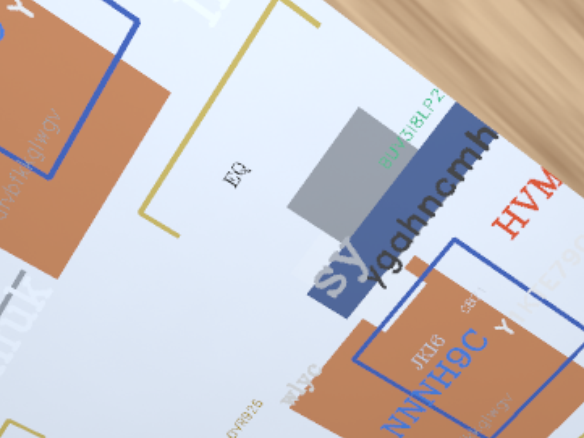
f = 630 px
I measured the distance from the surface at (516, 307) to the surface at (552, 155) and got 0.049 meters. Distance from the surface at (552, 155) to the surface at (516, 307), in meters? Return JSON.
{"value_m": 0.049}
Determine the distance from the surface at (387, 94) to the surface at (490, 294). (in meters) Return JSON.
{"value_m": 0.07}
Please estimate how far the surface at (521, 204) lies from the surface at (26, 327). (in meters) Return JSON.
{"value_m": 0.154}
